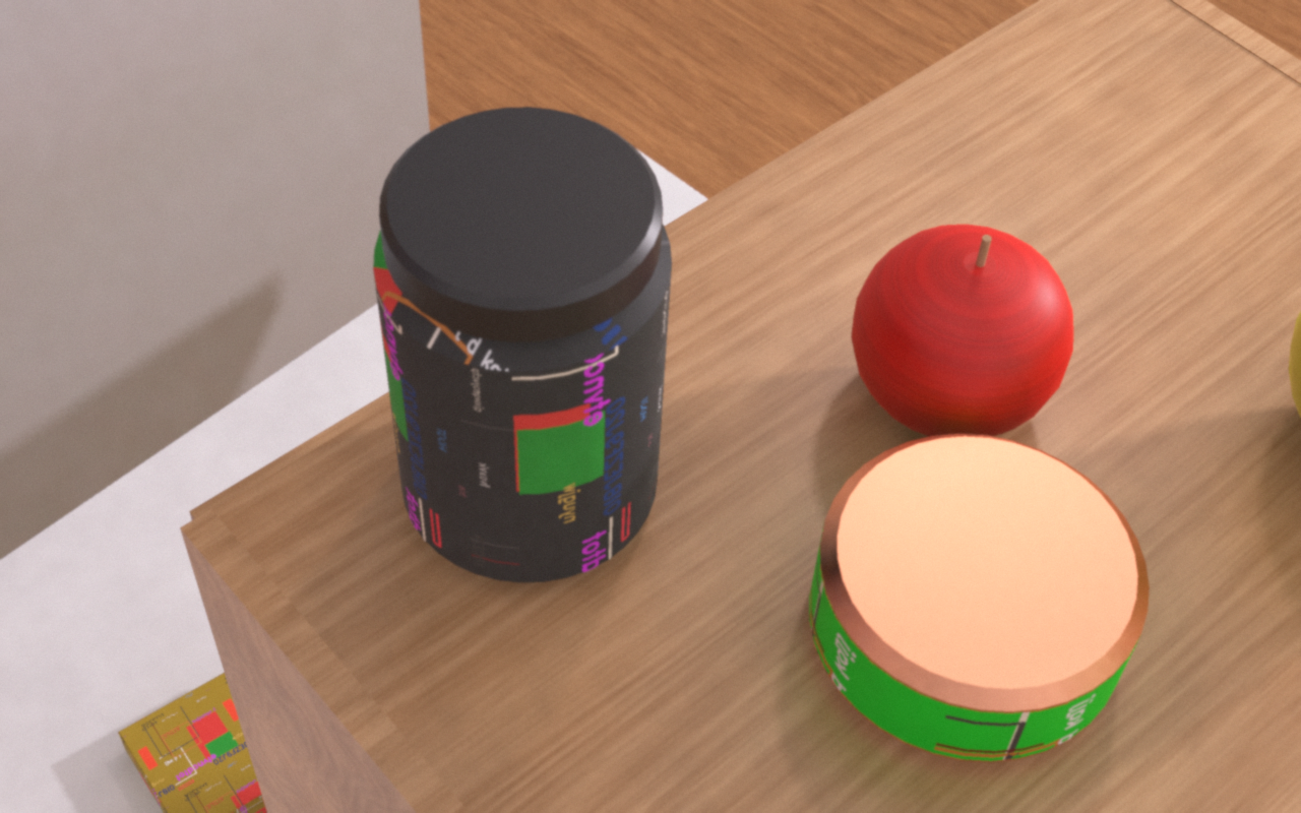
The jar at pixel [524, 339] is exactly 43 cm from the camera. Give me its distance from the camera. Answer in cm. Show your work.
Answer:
Depth ≈ 43.0 cm (as stated)
There's nothing to calculate: the depth is 43.0 cm.
